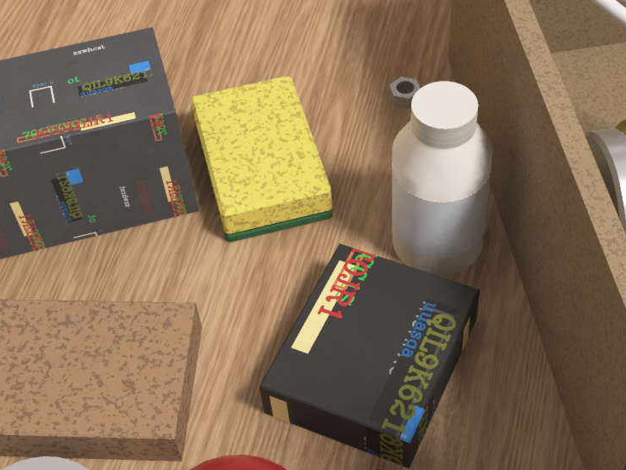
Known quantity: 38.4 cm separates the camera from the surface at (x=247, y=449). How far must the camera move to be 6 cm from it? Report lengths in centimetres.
Going by the figure you gave, it's 32.4 cm.
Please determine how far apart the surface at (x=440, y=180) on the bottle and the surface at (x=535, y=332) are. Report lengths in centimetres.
7.1 cm
